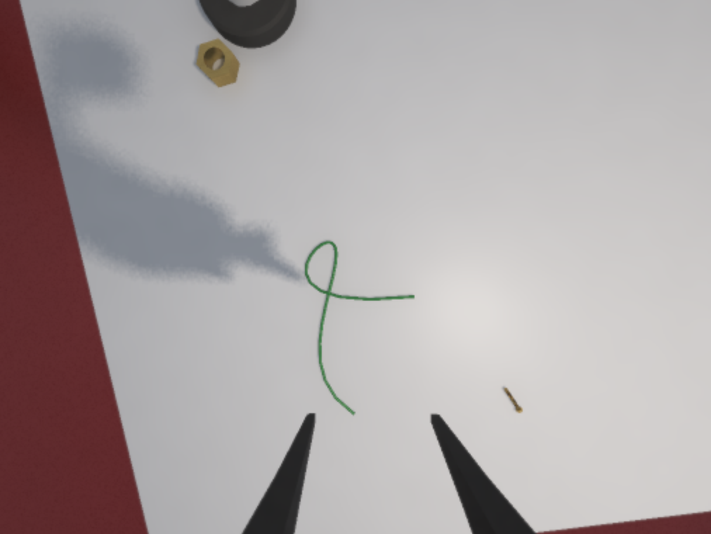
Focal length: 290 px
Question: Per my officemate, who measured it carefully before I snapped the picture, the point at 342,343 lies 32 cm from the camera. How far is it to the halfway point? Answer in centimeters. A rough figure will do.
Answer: 16 cm

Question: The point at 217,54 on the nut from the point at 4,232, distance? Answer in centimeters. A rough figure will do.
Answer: 167 cm

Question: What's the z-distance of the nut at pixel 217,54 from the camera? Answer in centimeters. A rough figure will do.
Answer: 29 cm

